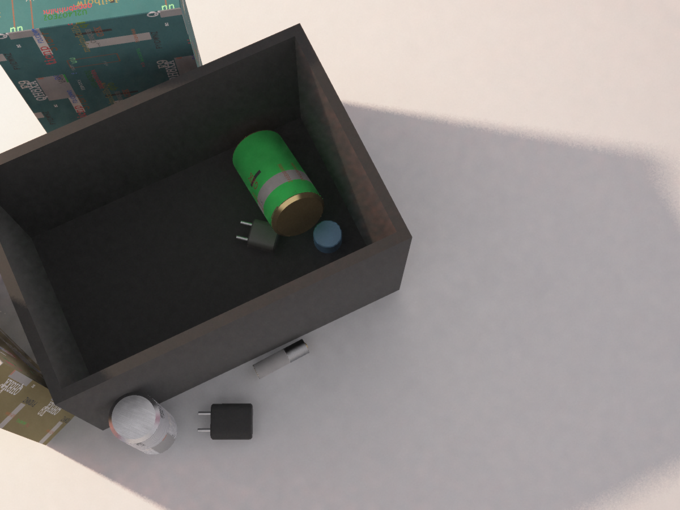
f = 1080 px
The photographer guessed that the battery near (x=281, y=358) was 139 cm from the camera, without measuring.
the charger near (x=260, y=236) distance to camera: 127 cm
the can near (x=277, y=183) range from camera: 121 cm
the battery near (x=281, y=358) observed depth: 124 cm
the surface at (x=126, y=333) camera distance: 126 cm
